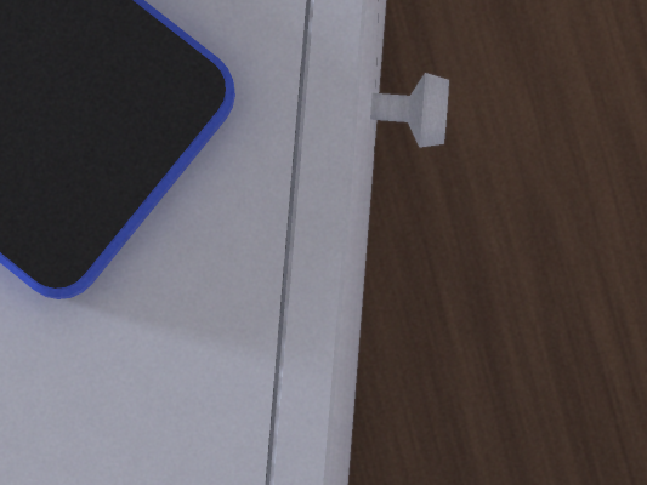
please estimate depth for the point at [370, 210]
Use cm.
118.3
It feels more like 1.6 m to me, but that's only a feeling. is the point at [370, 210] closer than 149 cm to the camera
yes
